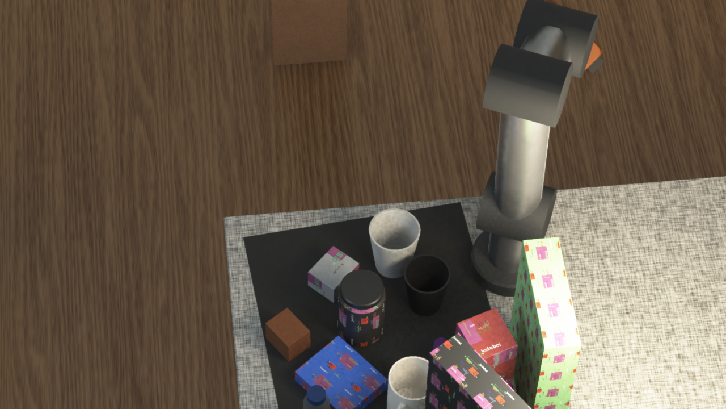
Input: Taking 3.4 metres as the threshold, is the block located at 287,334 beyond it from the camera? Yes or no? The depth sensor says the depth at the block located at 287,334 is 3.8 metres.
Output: Yes.
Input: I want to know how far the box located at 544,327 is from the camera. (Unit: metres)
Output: 3.5
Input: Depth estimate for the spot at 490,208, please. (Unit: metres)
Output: 3.8
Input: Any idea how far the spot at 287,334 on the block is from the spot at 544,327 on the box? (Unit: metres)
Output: 0.6
